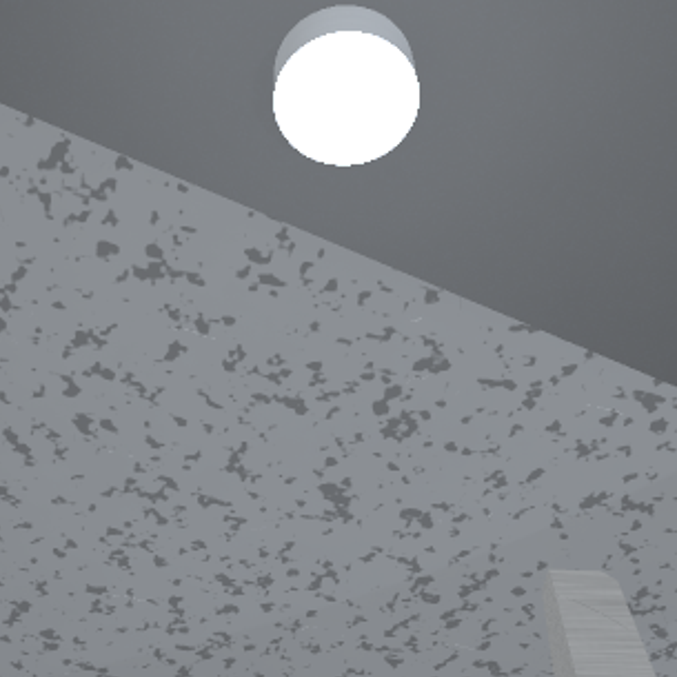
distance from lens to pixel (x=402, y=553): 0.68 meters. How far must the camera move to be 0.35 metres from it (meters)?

0.33 metres

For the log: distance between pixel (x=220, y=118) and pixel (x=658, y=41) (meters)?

~0.189 metres

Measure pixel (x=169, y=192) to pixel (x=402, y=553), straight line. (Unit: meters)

~0.294 metres

